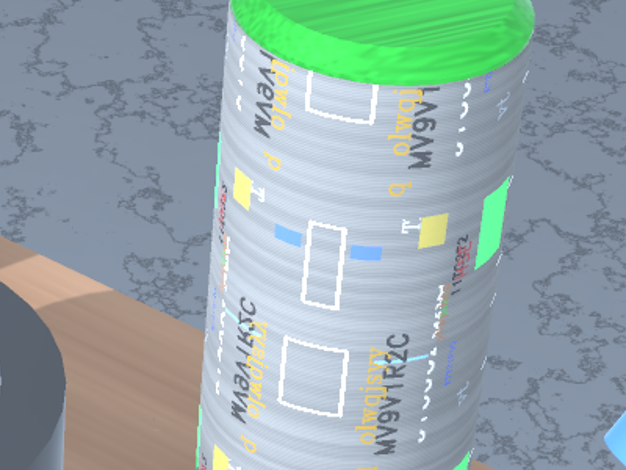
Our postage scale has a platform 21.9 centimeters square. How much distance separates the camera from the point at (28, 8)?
about 307.2 centimeters
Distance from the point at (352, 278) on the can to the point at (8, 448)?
about 7.3 centimeters
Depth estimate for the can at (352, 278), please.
about 46.3 centimeters
